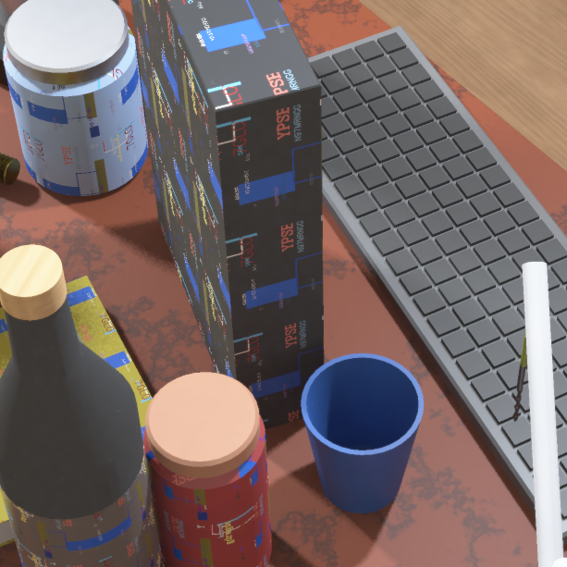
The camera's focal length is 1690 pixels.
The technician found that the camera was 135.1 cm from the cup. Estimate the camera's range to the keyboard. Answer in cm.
146 cm
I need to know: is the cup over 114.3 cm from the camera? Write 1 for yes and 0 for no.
1
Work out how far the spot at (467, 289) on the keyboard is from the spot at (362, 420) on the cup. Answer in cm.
17.5 cm
